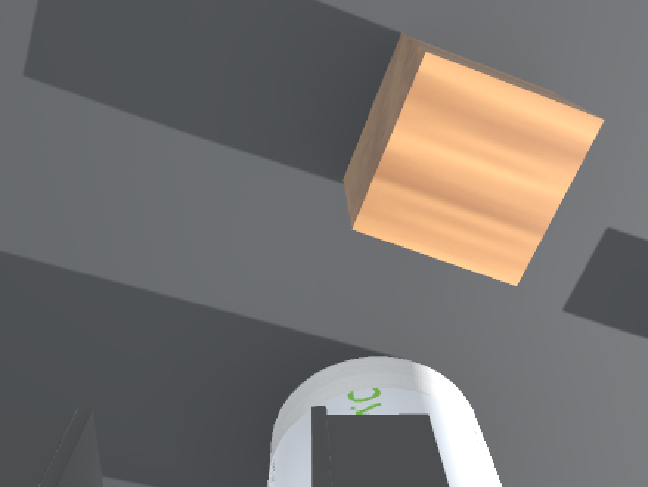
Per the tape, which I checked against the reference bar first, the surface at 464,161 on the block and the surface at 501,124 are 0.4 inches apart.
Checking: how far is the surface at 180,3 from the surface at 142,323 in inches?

3.5 inches

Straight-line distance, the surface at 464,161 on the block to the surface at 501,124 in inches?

0.4 inches

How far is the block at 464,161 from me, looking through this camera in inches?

6.1 inches

